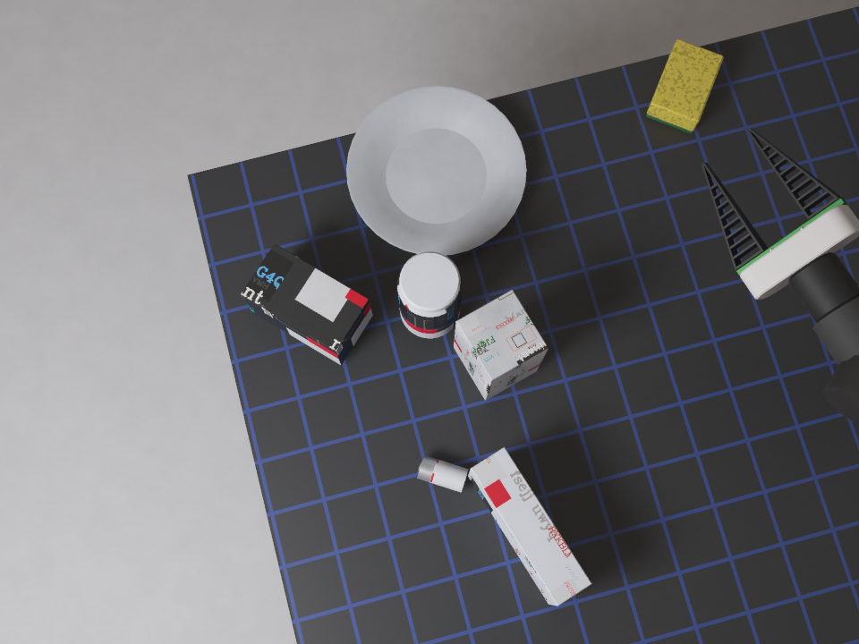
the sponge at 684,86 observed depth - 129cm
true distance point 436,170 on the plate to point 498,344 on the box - 27cm
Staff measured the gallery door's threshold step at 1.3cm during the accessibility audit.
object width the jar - 6cm
